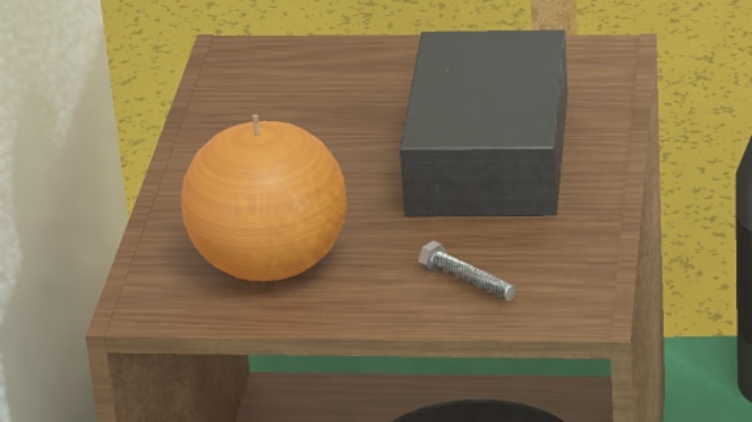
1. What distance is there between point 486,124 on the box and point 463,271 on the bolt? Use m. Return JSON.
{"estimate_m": 0.1}
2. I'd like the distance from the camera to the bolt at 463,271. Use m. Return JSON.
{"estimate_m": 1.4}
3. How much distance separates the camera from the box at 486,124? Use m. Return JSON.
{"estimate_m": 1.4}
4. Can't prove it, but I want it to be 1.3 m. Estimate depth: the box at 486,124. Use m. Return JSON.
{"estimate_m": 1.4}
